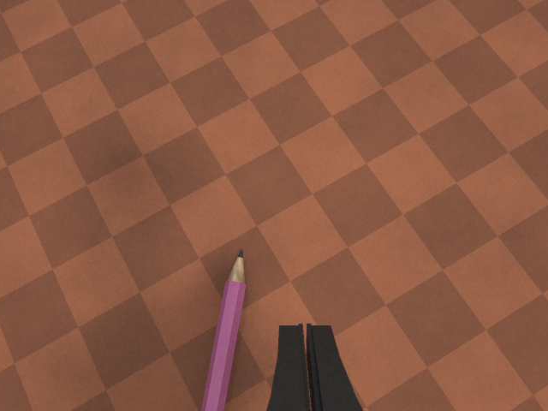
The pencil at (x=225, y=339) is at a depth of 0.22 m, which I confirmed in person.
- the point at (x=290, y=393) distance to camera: 0.09 m
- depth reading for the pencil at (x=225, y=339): 0.22 m
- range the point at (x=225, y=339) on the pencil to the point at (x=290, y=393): 0.13 m
